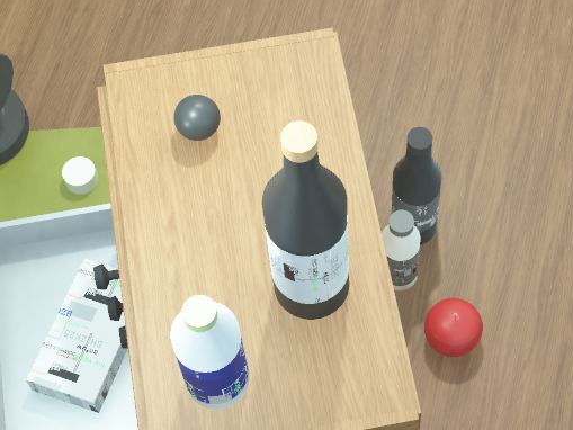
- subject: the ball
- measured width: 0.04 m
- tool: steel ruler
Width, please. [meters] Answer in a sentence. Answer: Width-wise, the ball comes in at 0.04 m.
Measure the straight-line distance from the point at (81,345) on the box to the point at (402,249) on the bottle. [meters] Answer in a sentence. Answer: The Euclidean distance from the point at (81,345) on the box to the point at (402,249) on the bottle measures 0.35 m.
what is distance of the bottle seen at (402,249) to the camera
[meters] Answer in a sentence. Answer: Measured from the camera, the bottle seen at (402,249) is 1.45 m away.
